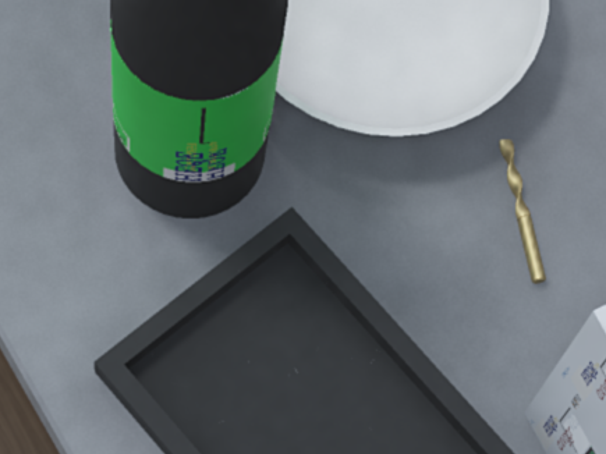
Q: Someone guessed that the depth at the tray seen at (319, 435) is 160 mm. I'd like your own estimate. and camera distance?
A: 766 mm.
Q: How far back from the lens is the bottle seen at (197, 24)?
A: 649 mm.
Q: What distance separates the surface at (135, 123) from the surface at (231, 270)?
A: 79 mm.
